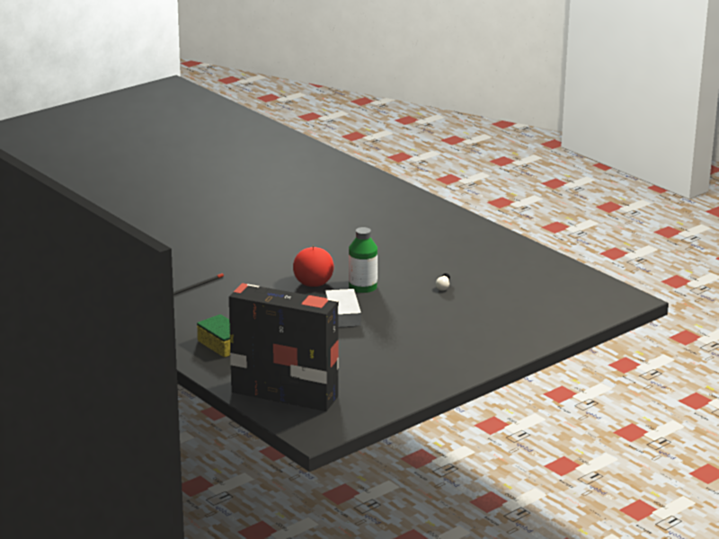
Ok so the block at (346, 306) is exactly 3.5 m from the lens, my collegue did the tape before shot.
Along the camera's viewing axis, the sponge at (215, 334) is 3.4 m out.
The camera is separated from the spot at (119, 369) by 2.9 m.
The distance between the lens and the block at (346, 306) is 3.5 m.
